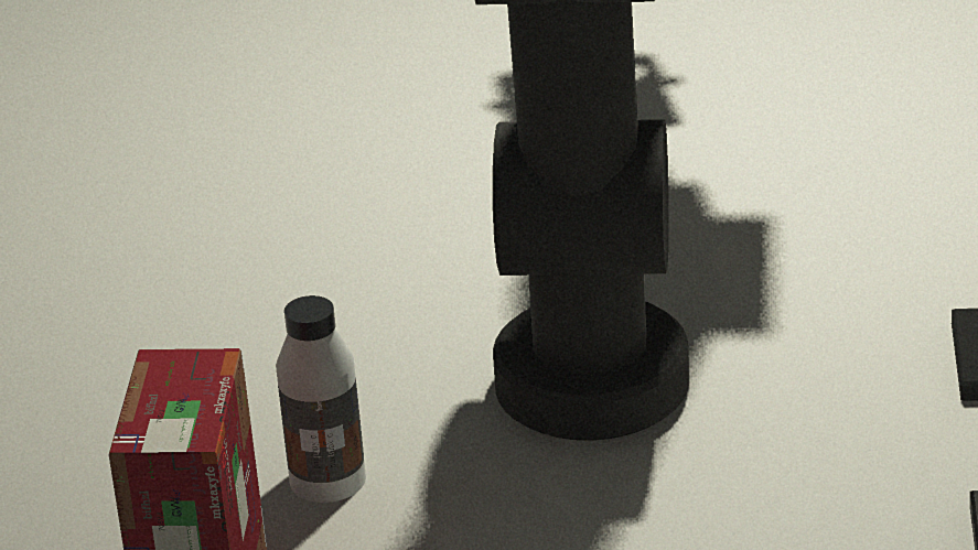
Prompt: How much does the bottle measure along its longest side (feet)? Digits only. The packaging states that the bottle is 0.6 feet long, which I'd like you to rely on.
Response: 0.6

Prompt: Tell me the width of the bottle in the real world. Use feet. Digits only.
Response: 0.2

